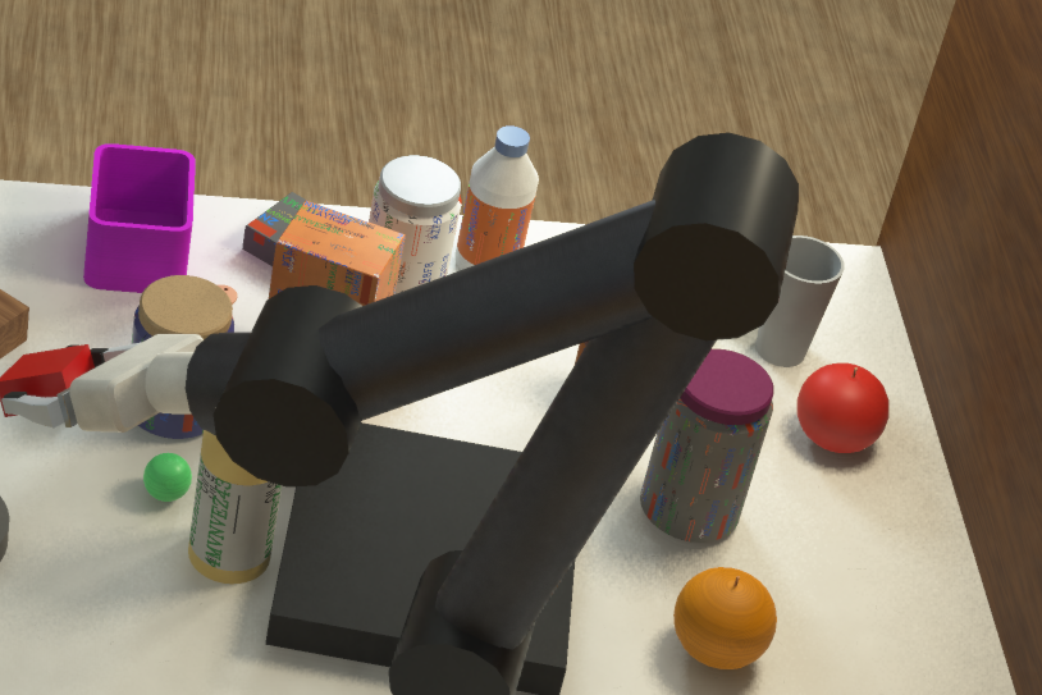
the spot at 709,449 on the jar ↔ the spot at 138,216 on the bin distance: 0.61 m
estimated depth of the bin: 2.47 m
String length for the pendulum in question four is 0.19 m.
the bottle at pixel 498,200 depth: 2.4 m
